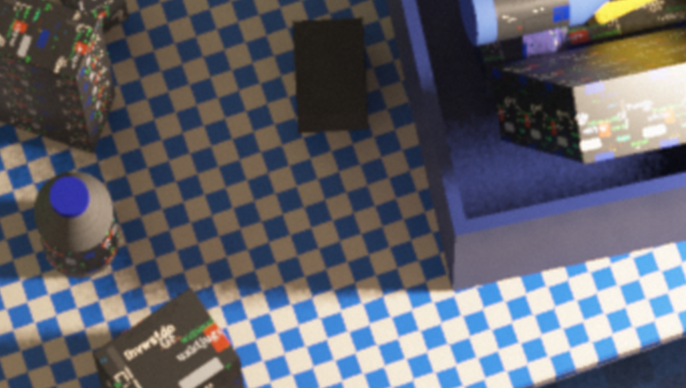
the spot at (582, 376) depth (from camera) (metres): 5.69
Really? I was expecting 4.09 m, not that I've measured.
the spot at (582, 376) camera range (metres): 5.69
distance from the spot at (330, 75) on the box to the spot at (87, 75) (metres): 0.24
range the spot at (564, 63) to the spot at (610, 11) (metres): 0.13
